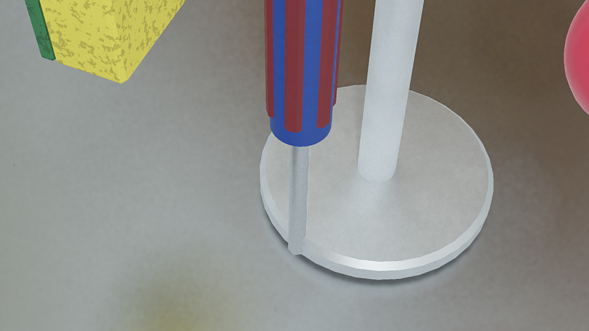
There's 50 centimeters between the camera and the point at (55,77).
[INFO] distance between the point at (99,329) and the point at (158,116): 12.7 centimeters.
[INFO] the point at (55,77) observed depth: 50 centimeters.
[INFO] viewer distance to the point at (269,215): 44 centimeters.
